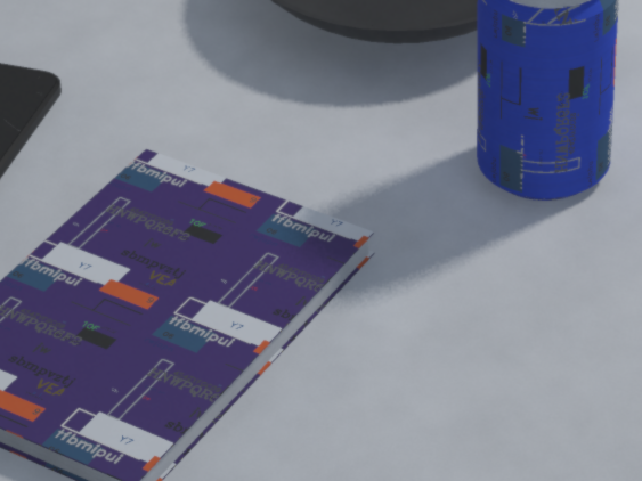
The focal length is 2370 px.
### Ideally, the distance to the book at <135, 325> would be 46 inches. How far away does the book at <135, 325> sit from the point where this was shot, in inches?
About 39.5 inches

